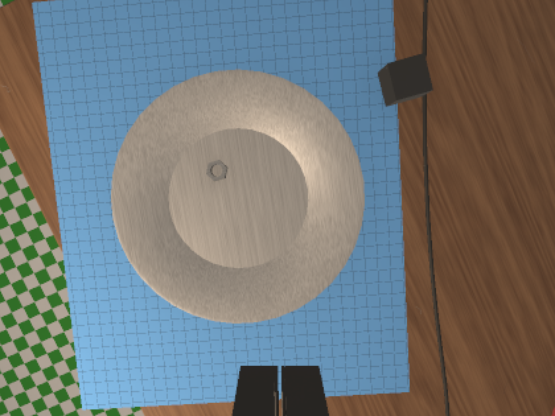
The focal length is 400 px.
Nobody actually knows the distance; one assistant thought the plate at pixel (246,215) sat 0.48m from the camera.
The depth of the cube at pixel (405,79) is 0.313m.
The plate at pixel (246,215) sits 0.346m from the camera.
